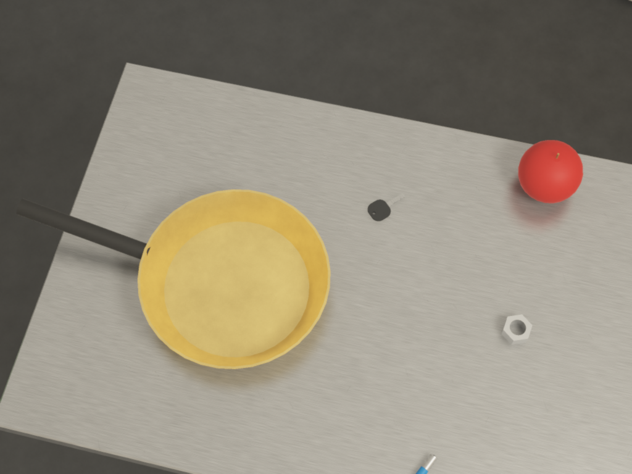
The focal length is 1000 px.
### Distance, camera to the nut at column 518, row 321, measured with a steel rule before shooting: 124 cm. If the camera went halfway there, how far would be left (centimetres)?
62 cm

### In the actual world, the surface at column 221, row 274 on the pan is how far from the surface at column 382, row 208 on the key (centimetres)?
22.8 cm

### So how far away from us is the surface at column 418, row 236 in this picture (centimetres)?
129.9 cm

